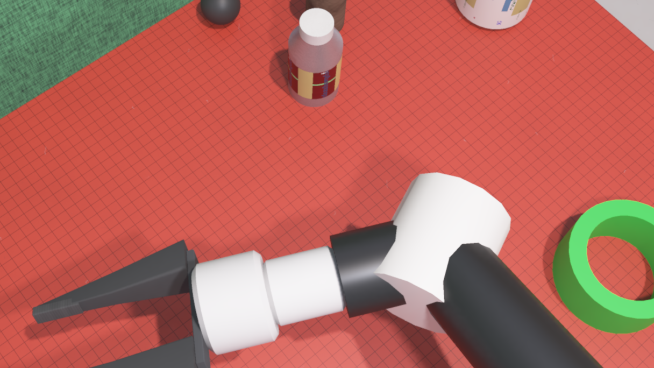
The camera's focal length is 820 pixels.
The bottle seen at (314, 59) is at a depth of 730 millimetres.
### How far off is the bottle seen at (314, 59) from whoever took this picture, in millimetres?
730 millimetres, as you mentioned.

